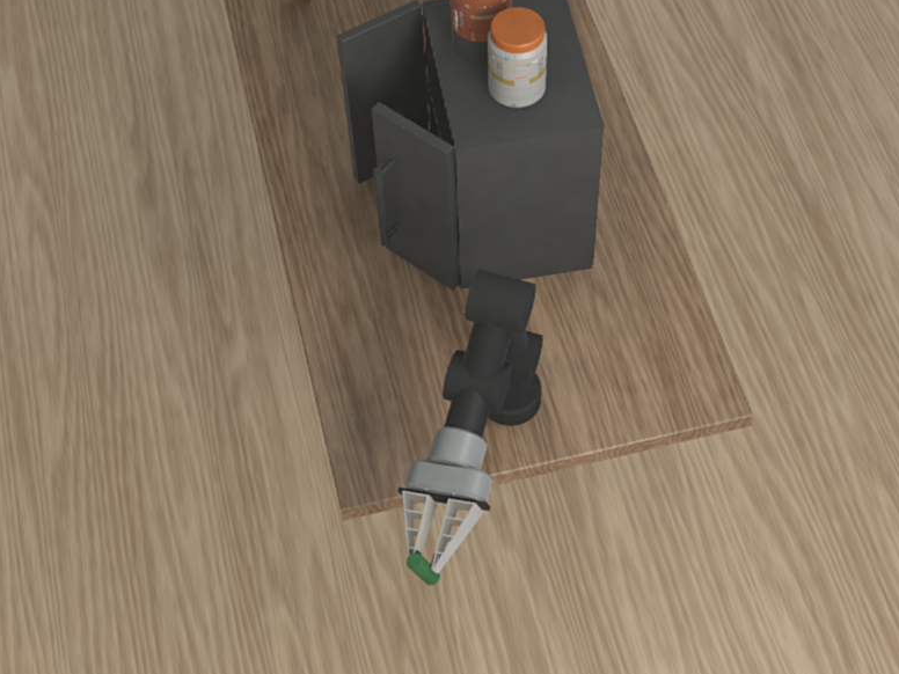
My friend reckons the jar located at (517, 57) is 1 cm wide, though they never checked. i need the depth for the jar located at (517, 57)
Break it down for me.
Actual span ≈ 6.9 cm
Edge pixels: (488, 57), (546, 57)
Span in the image = 546 - 488 = 58 px
Focal length ≈ 1650 px
Distance = focal length × actual span / span in the image = 1650 × 6.9 / 58 = 196.3 cm
